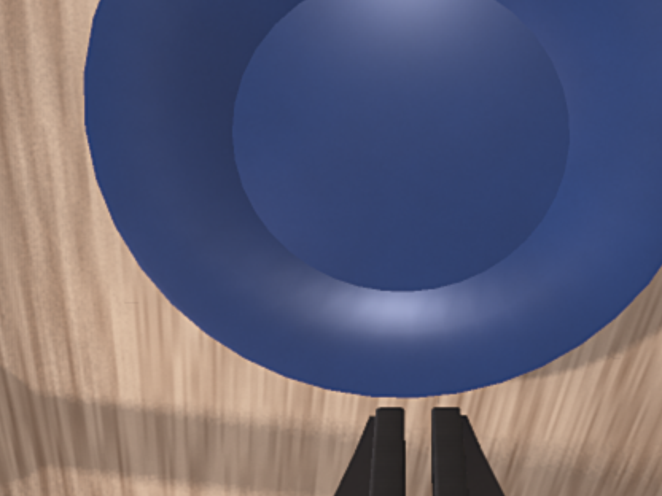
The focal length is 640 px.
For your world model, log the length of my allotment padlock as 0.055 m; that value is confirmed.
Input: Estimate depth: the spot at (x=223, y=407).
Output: That's 0.299 m.
